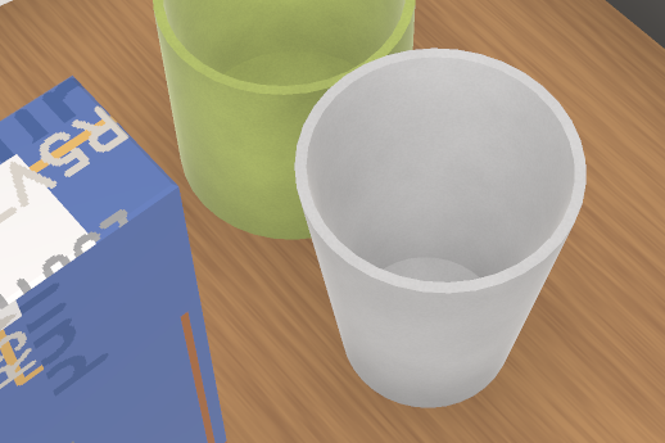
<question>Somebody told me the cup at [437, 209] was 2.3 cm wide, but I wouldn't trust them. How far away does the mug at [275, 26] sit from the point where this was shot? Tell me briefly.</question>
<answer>Its depth is about 49.5 cm.</answer>
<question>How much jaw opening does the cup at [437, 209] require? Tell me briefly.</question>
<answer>7.2 cm or so.</answer>
